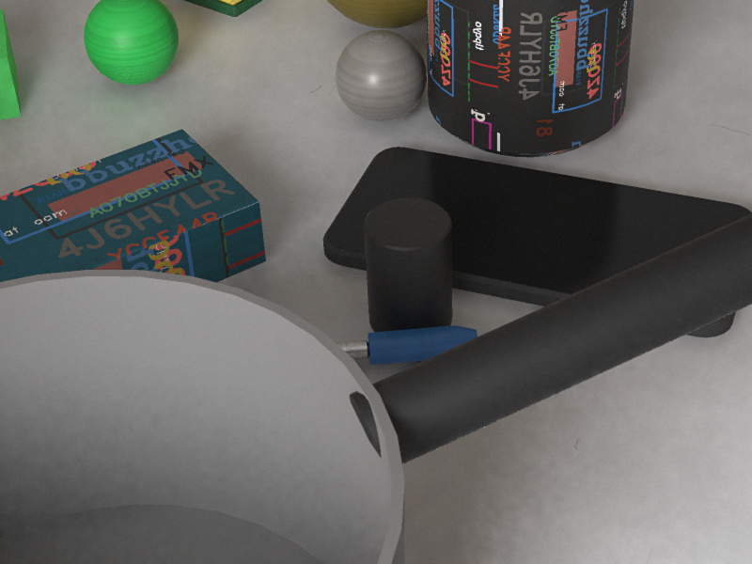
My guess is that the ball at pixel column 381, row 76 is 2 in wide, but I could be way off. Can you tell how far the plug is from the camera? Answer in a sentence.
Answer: The camera is 19.5 in from the plug.
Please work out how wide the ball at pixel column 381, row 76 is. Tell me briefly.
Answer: Somewhere near 1.5 in.
